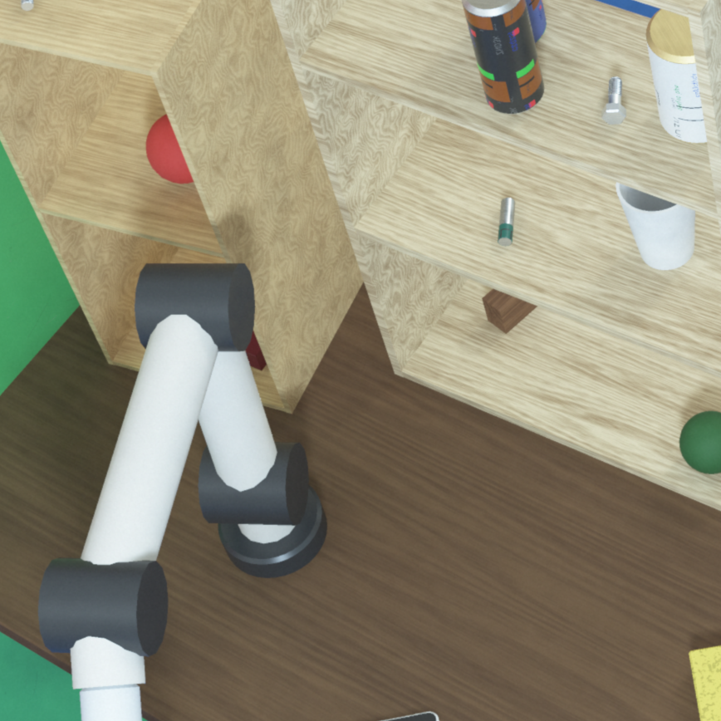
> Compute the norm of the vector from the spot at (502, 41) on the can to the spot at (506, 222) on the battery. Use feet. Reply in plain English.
The vector from the spot at (502, 41) on the can to the spot at (506, 222) on the battery has a length of 1.1 feet.
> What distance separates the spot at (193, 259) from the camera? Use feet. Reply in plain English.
Seen from the camera, the spot at (193, 259) lies at a depth of 9.5 feet.
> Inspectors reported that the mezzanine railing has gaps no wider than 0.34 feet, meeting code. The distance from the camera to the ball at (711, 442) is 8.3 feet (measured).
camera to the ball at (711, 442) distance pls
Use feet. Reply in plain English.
Relative to the camera, the ball at (711, 442) sits at a depth of 8.3 feet.
